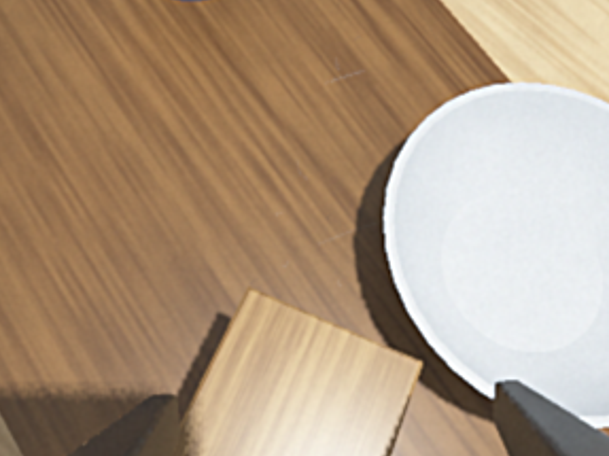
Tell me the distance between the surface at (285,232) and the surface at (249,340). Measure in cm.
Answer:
7.4 centimeters
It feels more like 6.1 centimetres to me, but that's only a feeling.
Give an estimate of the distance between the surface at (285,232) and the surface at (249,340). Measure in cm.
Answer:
7.4 centimeters
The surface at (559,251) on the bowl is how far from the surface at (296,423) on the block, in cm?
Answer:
13.5 centimeters
